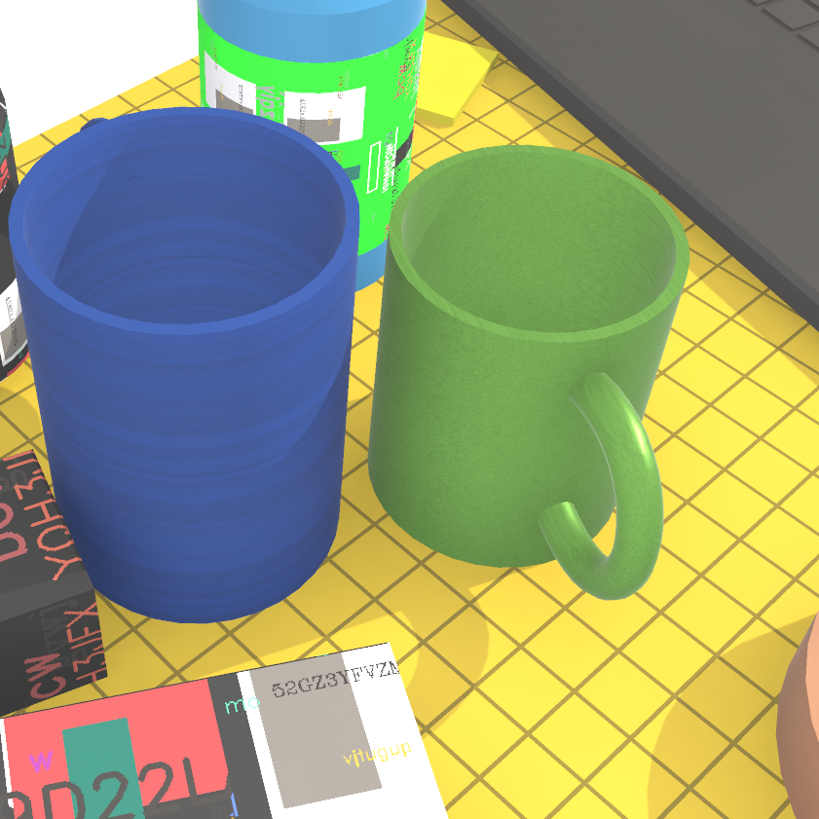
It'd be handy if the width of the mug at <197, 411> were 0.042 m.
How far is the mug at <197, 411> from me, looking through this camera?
Looks like 0.288 m.
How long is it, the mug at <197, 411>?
Around 0.125 m, longest side.
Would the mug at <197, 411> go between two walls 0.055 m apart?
No
